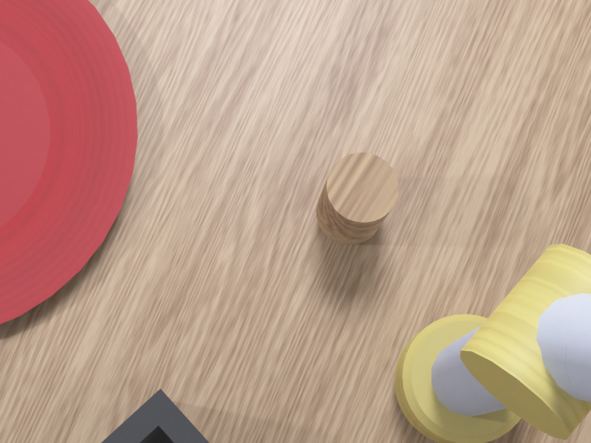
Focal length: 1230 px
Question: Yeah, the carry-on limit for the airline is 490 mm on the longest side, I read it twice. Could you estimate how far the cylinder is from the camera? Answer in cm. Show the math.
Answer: Actual size ~ 3.6 cm
Endpoints: (325, 183), (387, 214)
Apparent size = sqrt((387 - 325)**2 + (214 - 183)**2) = 69 px
Distance from the camera = focal length * actual size / apparent size = 1230 * 3.6 / 69 = 64.2 cm
